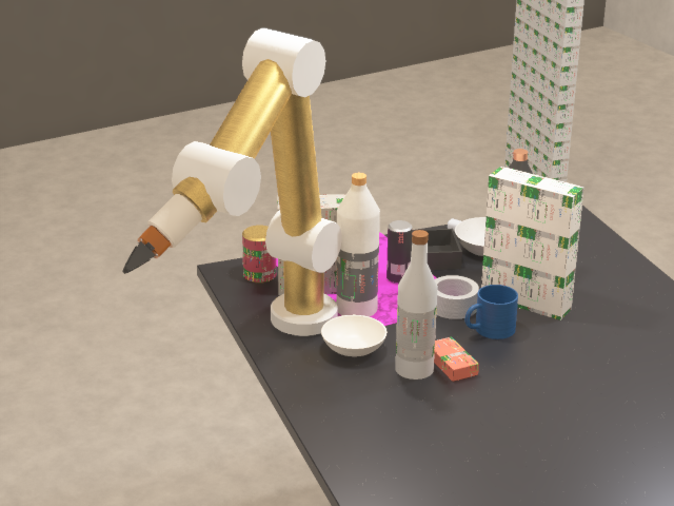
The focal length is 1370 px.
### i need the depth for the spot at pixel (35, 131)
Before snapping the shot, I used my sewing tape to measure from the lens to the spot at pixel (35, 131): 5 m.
5 m

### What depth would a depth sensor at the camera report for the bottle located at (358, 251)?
roughly 2.36 m

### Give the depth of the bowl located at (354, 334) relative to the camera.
roughly 2.37 m

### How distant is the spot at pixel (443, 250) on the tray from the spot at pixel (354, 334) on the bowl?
roughly 0.37 m

